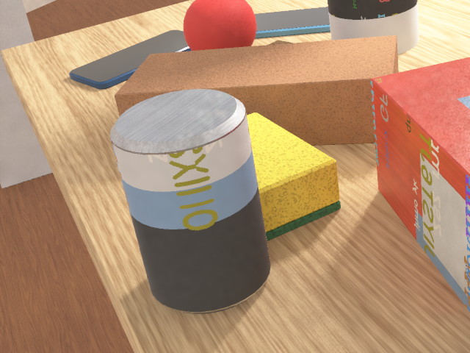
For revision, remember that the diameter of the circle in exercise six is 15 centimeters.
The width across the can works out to 7 centimeters.
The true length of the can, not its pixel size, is 13 centimeters.
